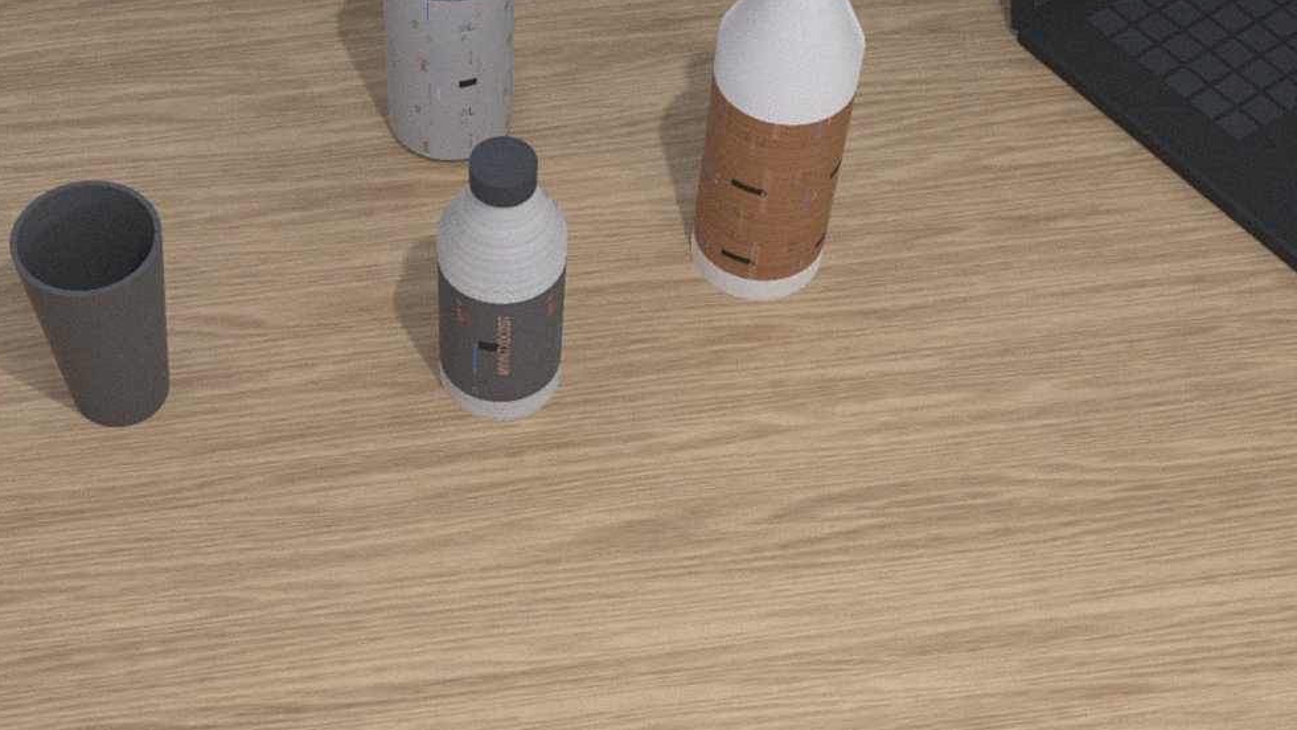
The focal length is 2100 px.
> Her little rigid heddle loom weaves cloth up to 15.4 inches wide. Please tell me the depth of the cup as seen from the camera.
36.9 inches
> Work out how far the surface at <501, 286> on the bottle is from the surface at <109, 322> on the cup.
6.9 inches
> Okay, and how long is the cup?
4.7 inches
